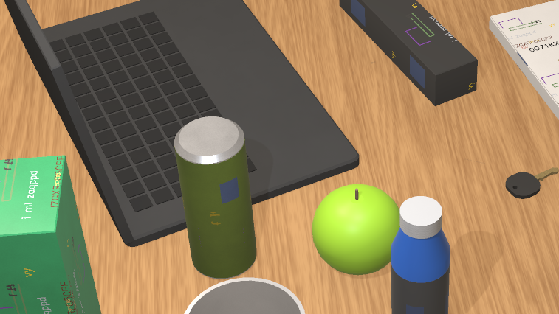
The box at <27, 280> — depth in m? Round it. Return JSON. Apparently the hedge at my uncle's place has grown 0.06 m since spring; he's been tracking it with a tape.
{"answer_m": 0.86}
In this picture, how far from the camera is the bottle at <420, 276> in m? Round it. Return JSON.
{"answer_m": 0.94}
